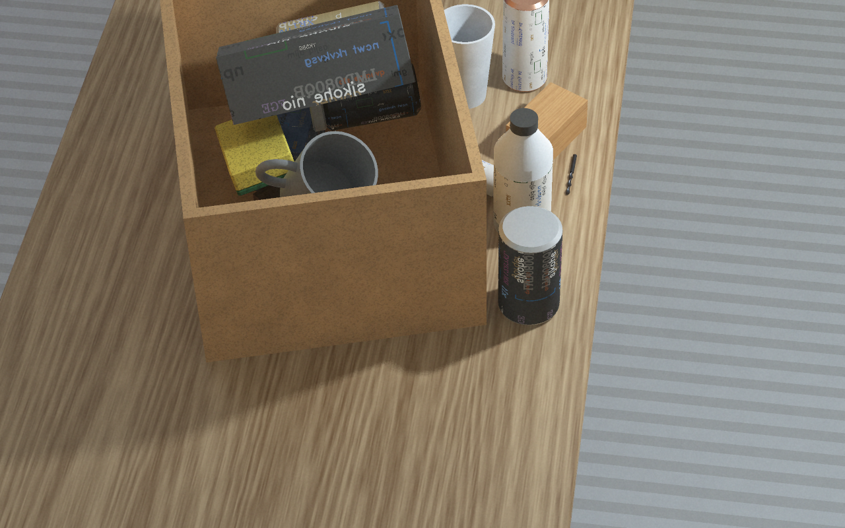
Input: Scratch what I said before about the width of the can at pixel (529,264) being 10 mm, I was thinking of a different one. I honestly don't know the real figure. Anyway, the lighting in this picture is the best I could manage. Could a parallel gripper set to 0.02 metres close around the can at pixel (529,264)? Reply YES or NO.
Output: NO
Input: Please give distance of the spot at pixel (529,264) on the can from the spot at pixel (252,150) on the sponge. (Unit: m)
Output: 0.33 metres
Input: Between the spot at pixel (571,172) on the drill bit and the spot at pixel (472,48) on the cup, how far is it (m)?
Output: 0.18 metres
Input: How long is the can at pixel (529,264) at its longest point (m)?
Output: 0.13 metres
